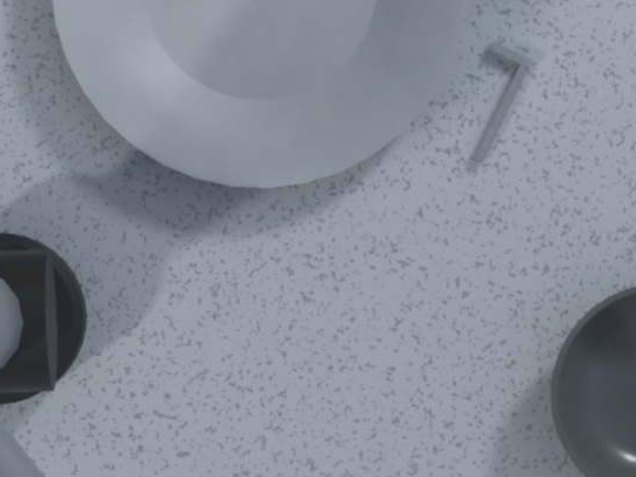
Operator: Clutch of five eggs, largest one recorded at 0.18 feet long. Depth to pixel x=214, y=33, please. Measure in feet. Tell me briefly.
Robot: Measured from the camera, pixel x=214, y=33 is 4.5 feet away.
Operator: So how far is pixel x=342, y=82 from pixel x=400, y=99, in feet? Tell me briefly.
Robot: As the crow flies, pixel x=342, y=82 to pixel x=400, y=99 is 0.1 feet.
